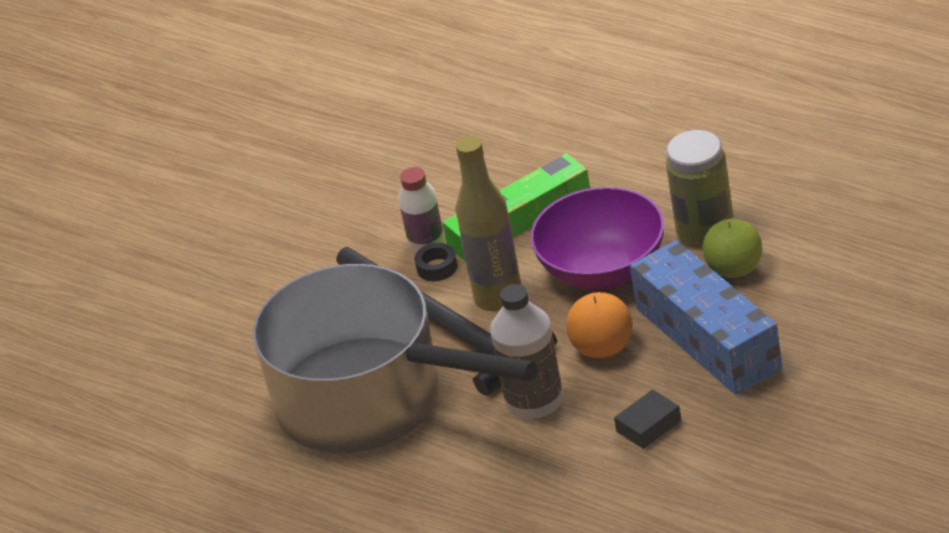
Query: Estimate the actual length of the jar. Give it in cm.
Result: I make the jar about 12 cm.
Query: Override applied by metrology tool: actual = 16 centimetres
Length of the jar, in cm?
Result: No need to estimate: it's 16 cm.
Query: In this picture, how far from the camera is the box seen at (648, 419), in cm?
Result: Depth: 498 cm.
